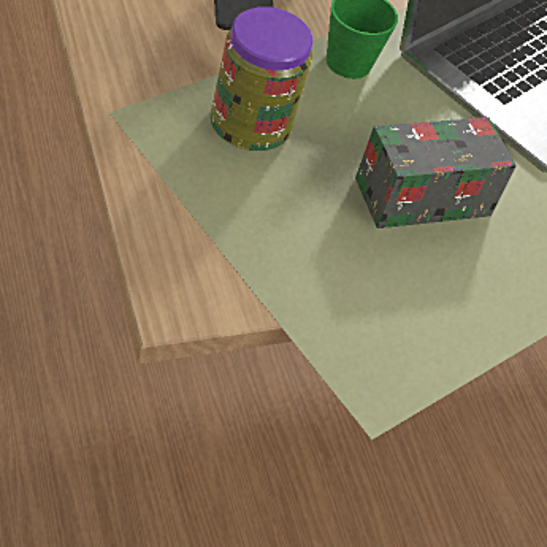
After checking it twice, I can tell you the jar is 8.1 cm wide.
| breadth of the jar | 8.1 cm |
